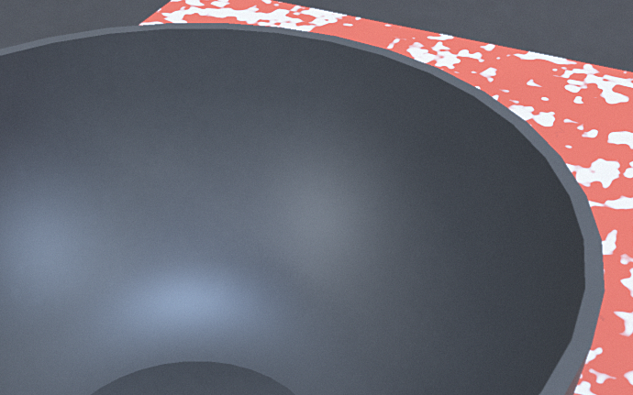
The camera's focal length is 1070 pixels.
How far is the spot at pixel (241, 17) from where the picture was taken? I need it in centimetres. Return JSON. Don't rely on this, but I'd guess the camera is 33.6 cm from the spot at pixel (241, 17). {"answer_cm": 39.9}
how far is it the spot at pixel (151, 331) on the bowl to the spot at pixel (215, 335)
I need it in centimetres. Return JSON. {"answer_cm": 1.5}
